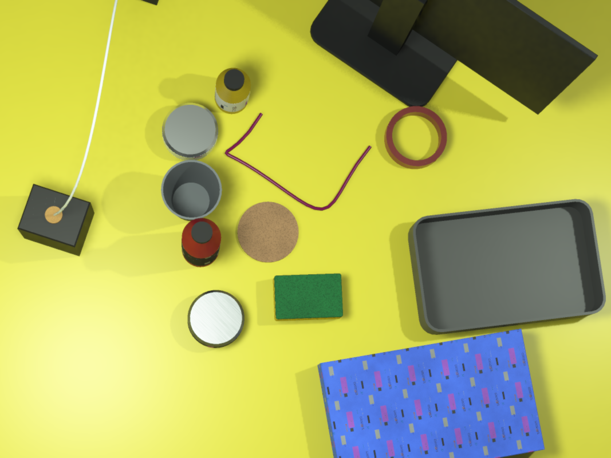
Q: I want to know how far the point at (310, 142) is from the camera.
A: 2.31 meters or so.
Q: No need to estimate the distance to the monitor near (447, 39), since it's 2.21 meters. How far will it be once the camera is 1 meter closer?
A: That would be 1.21 meters.
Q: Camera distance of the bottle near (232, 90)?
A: 2.2 meters.
